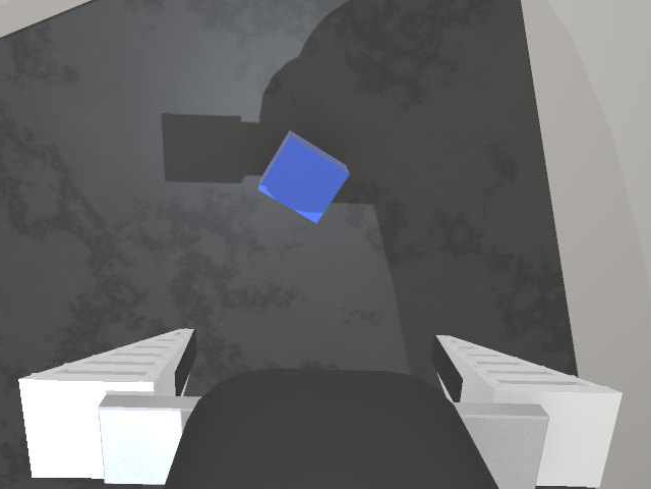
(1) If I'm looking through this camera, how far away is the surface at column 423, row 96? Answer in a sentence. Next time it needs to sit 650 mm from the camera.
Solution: The camera sees the surface at column 423, row 96 at a depth of 379 mm.
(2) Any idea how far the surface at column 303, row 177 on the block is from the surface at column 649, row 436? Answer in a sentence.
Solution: Measured in 3D, the distance from the surface at column 303, row 177 on the block to the surface at column 649, row 436 is 1560 mm.
